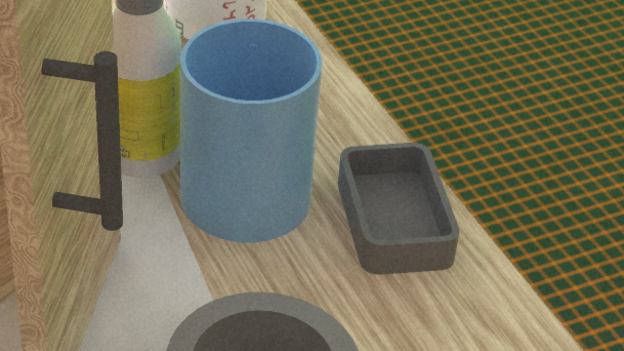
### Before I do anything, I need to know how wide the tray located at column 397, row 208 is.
It's about 6.3 centimetres across.

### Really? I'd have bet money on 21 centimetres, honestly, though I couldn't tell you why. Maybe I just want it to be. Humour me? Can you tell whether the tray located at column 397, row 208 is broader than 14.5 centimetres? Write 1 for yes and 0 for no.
0

